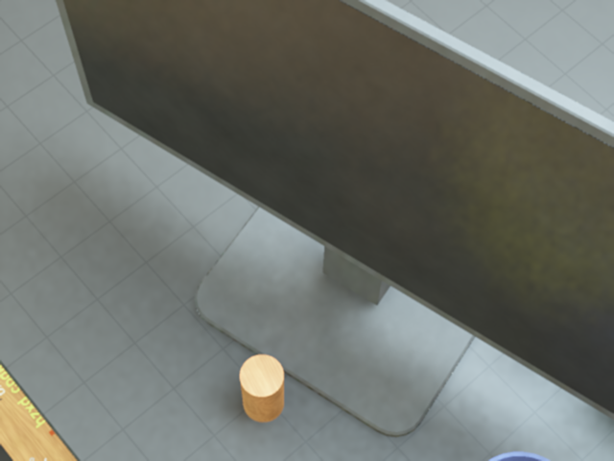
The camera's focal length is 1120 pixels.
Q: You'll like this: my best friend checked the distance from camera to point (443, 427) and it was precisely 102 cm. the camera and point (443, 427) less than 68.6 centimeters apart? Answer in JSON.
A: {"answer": false}
